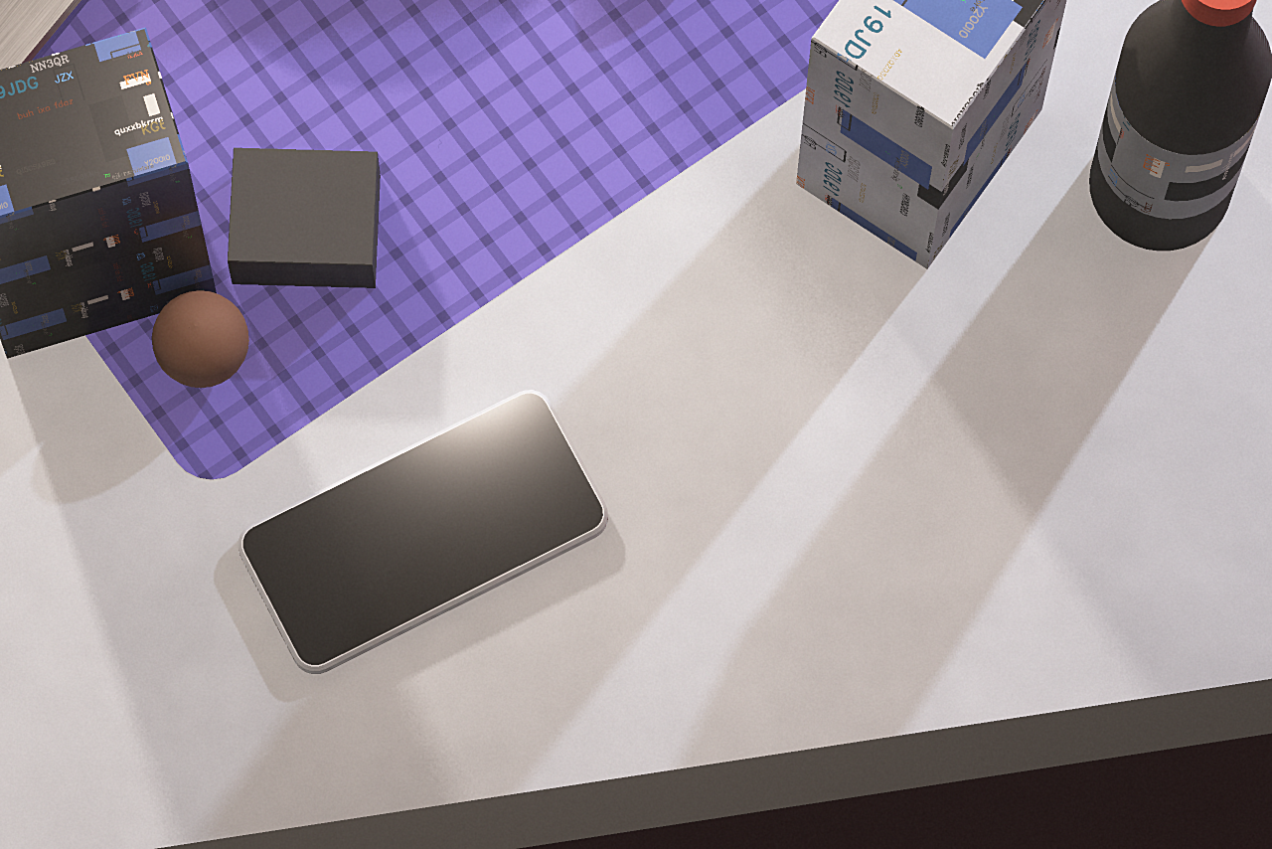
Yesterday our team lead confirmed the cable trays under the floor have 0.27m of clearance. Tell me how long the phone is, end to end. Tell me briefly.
The span of the phone along its longest direction is 0.14m.

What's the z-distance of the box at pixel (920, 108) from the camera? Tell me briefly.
The box at pixel (920, 108) has a depth from the camera of 2m.

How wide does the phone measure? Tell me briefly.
In reality, the phone is 0.07m wide.

